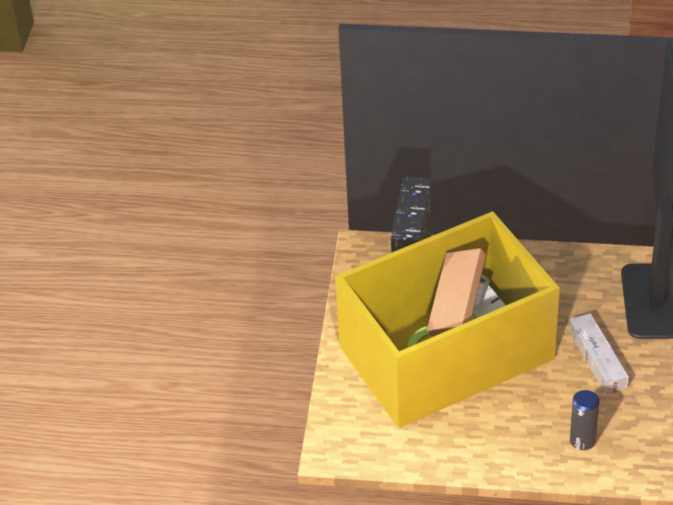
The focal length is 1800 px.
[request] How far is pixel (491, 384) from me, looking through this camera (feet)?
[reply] I'd say 12.3 ft.
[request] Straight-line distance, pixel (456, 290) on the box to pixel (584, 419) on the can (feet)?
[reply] The distance is about 1.2 ft.
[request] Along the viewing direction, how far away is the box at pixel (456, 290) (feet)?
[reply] 12.2 ft from the camera.
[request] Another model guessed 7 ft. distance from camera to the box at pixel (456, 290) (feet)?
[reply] The box at pixel (456, 290) sits about 12.2 ft away.
